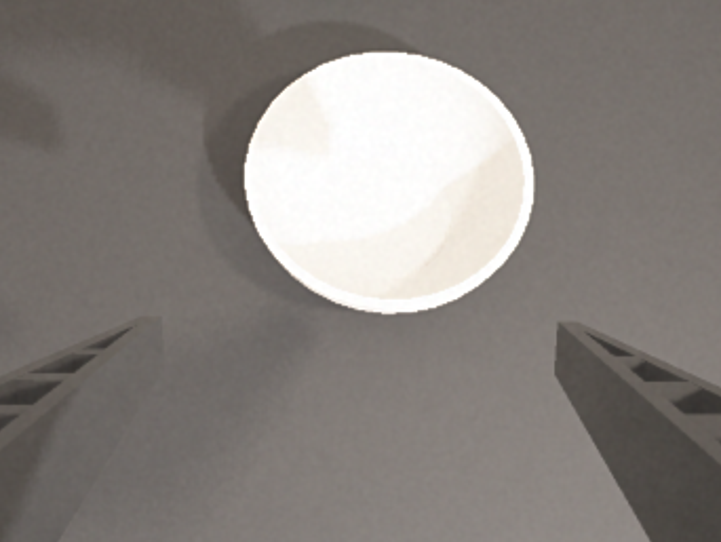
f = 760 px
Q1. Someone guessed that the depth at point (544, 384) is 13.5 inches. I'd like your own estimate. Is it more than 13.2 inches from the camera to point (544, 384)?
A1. no

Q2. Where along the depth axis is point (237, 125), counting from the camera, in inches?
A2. 12.4

